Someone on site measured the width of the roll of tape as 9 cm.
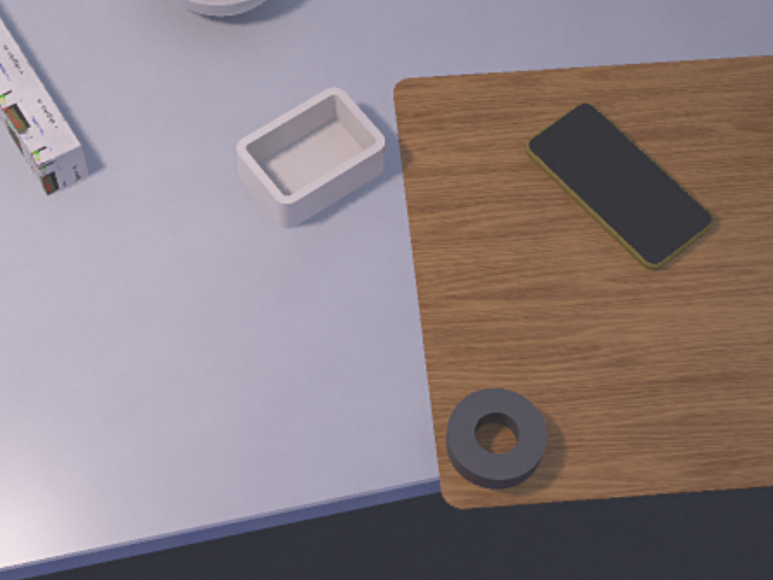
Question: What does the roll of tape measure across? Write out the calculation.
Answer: Actual span ≈ 9.0 cm, as given
There's nothing to calculate: the width is 9.0 cm.
